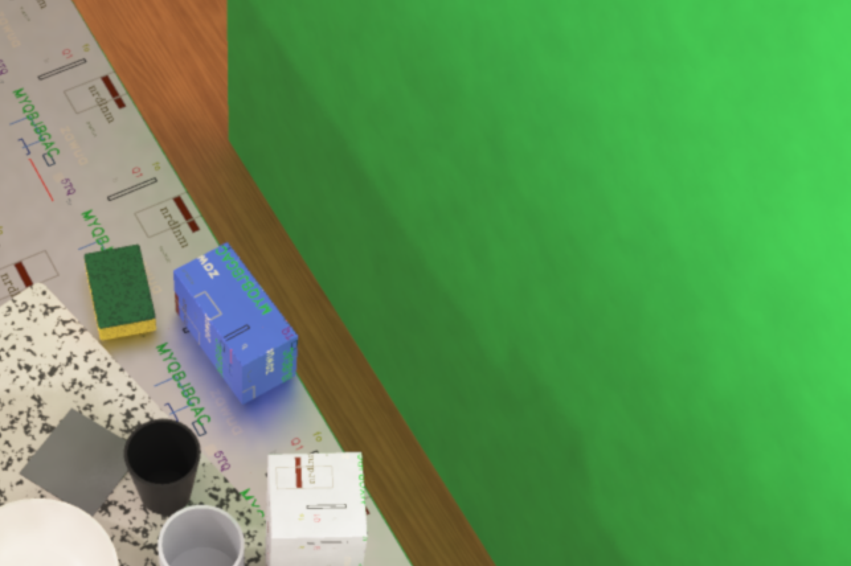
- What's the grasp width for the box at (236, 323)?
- 0.08 m
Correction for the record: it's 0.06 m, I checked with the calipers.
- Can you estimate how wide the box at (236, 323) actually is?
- 0.06 m
